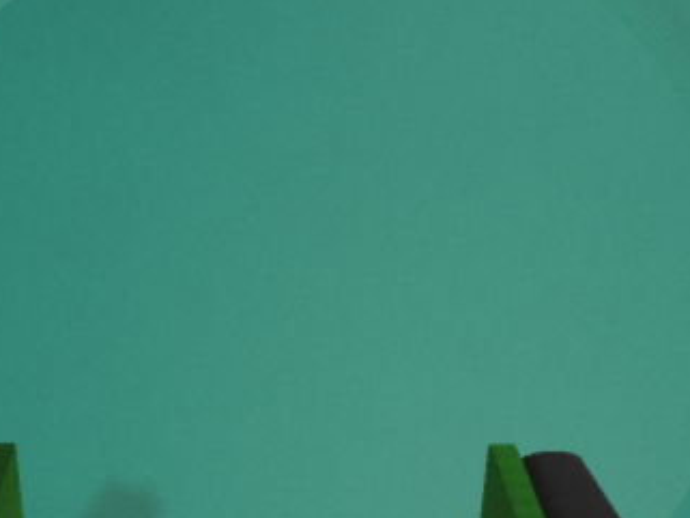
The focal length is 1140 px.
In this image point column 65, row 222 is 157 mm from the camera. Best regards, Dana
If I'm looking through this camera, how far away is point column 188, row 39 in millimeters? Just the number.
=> 153
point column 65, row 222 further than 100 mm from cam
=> yes
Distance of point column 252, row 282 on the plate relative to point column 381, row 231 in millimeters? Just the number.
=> 19
